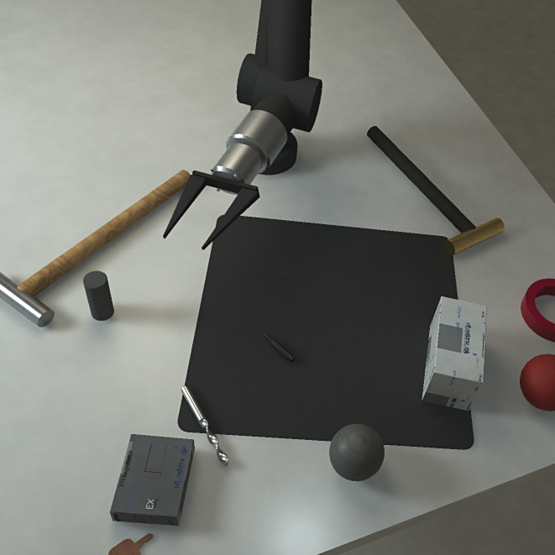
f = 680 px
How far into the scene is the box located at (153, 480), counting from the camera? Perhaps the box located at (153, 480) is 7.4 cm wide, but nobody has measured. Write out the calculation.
True span ≈ 7.6 cm
Edge pixels: (120, 473), (186, 486)
Span in pixels = √((186 - 120)² + (486 - 473)²) = 67 px
Distance = focal length · true span / span in pixels = 680 · 7.6 / 67 = 77.1 cm
